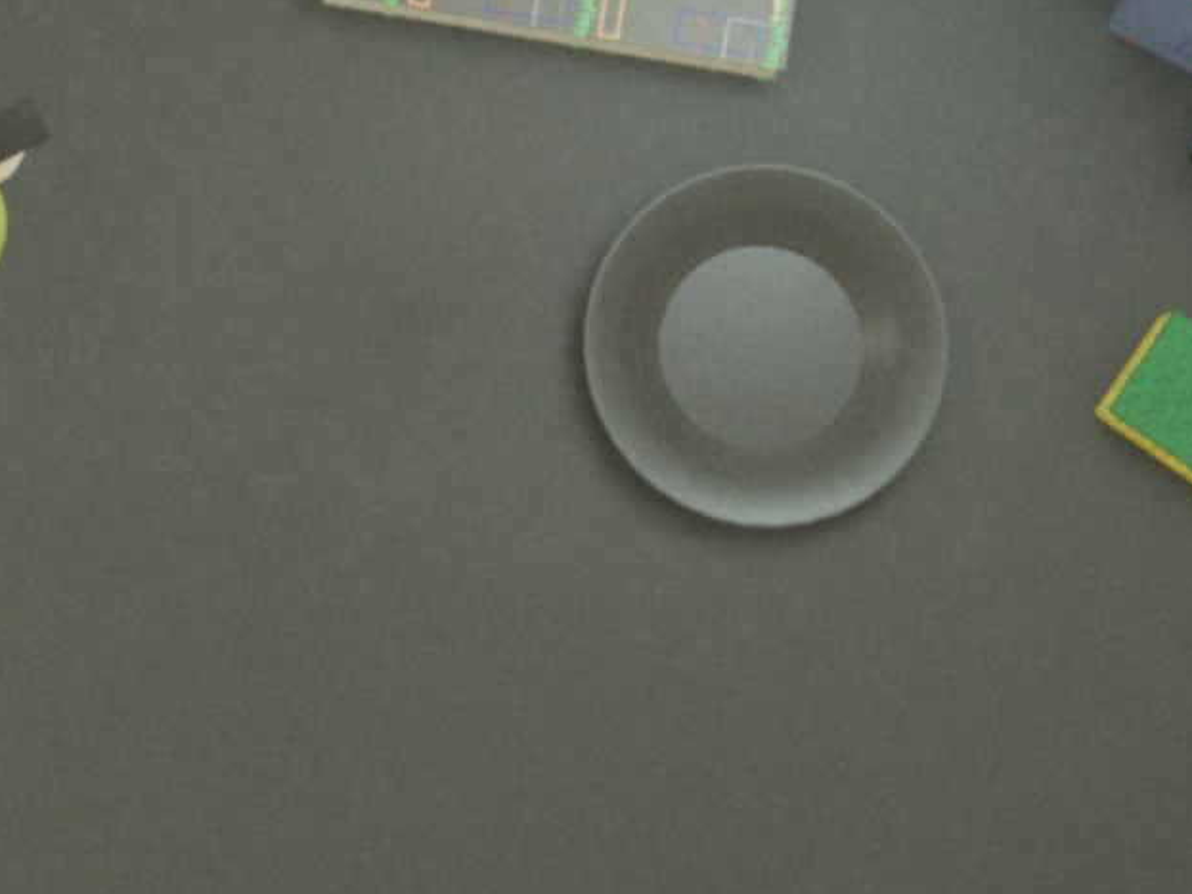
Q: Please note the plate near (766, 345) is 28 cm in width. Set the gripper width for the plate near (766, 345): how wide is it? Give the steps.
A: Real span = 28.0 cm (from the question)
So the width is 28.0 cm.
